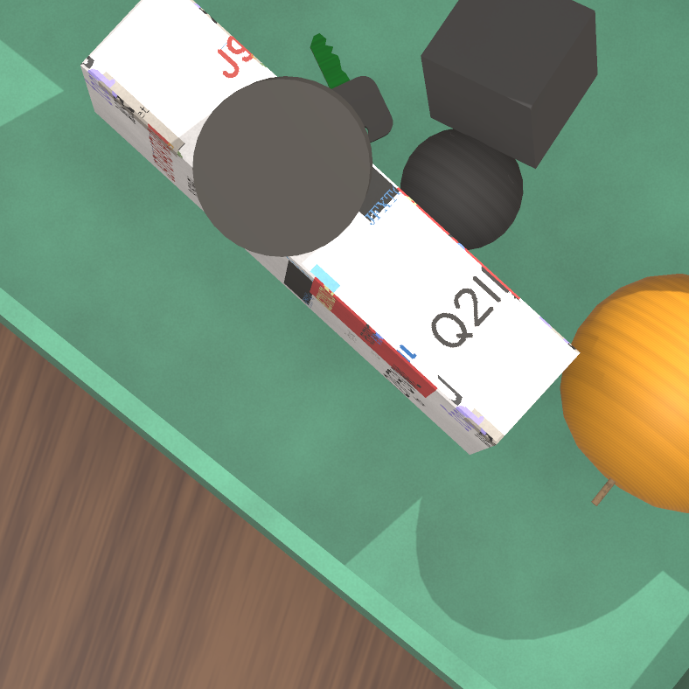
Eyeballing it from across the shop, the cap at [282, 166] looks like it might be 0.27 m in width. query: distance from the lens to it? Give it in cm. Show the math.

Physical size: about 5.6 cm
Edges: (219, 230), (347, 102)
Size in the image = sqrt((347 - 219)^2 + (230 - 102)^2) = 181 px
Focal length: about 2610 px
Distance from the camera = focal length * physical size / size in the image = 2610 * 5.6 / 181 = 80.8 cm
